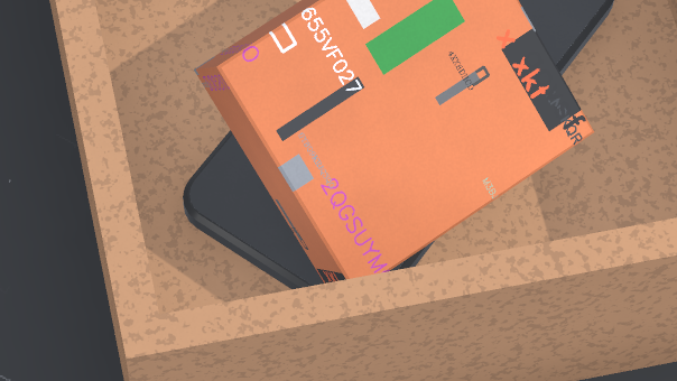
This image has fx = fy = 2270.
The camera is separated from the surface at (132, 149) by 688 mm.
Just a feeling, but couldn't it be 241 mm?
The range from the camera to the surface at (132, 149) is 688 mm.
